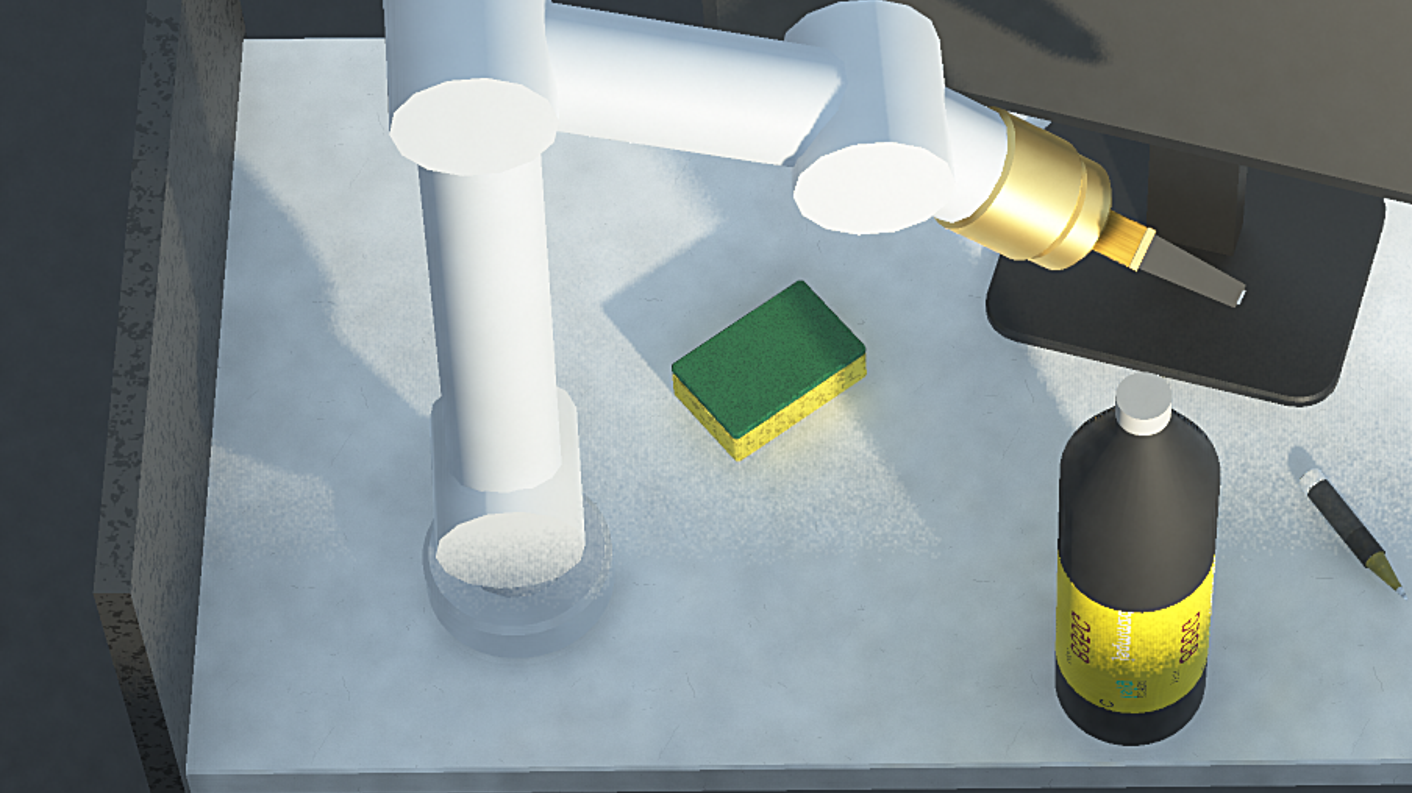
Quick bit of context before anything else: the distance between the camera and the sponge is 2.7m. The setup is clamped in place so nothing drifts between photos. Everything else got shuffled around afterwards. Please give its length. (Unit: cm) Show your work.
Depth = 270.0 cm, as given
Edges: (697, 419), (841, 320)
Size in the image = sqrt((841 - 697)^2 + (419 - 320)^2) = 175 px
Focal length: about 5270 px
Actual size = depth * size in the image / focal length = 270.0 * 175 / 5270 = 9.0 cm
